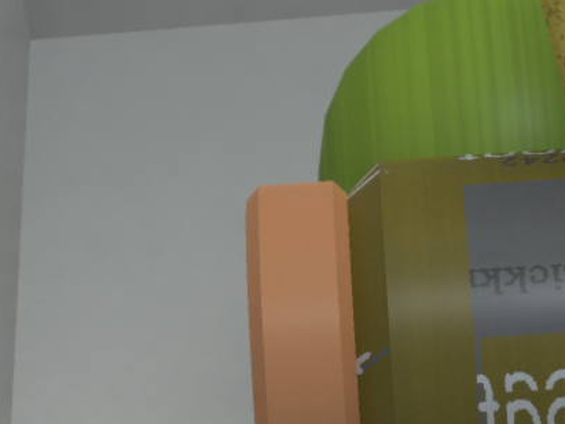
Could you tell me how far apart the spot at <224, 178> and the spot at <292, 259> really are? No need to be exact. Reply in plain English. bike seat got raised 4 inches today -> Straight-line distance, the spot at <224, 178> to the spot at <292, 259>: 6 inches.
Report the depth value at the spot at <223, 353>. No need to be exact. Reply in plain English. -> Along the camera's viewing axis, the spot at <223, 353> is 26 inches out.
